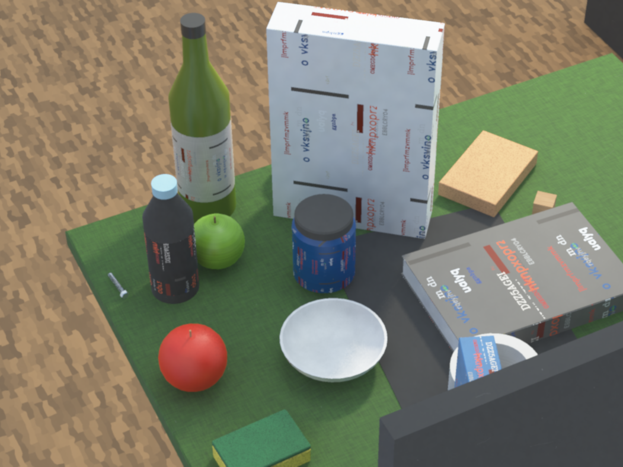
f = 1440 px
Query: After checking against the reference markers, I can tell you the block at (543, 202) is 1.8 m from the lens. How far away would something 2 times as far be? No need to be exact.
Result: That would be 3.6 m.
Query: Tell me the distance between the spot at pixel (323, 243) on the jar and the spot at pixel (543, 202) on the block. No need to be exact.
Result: 0.3 m
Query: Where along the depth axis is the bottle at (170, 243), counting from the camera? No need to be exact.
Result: The depth is 1.6 m.
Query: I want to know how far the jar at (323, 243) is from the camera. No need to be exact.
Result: Depth: 1.7 m.
